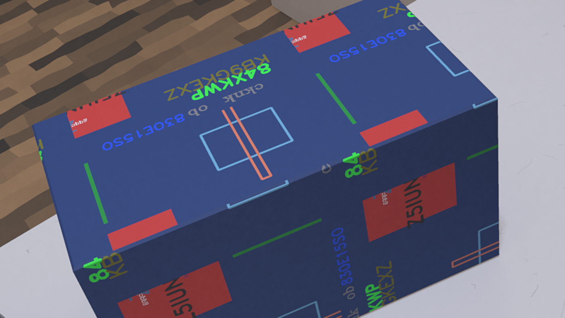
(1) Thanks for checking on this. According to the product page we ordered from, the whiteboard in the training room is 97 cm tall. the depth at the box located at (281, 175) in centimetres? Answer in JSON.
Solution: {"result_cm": 24.4}
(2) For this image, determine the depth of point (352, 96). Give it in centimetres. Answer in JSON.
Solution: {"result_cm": 26.4}
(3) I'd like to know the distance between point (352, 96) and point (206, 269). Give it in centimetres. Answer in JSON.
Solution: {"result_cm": 6.7}
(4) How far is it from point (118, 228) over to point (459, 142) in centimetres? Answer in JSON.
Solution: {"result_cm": 10.1}
